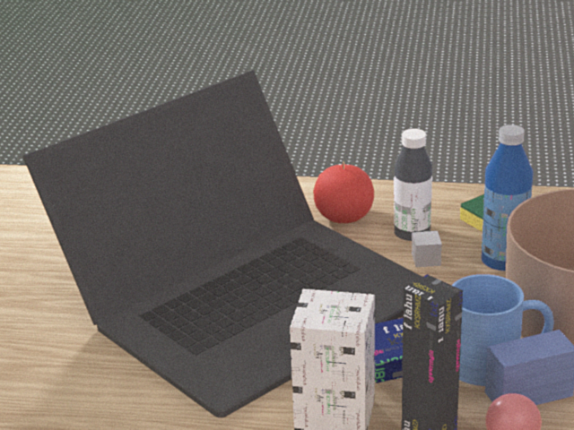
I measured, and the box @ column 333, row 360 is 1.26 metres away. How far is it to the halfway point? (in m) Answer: It works out to 0.63 metres.
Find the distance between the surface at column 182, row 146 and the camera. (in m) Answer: That's 1.59 metres.
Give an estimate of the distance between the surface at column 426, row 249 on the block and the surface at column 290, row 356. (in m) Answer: Straight line: 0.27 metres.
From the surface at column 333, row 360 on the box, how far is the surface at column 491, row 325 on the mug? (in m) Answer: Straight line: 0.19 metres.
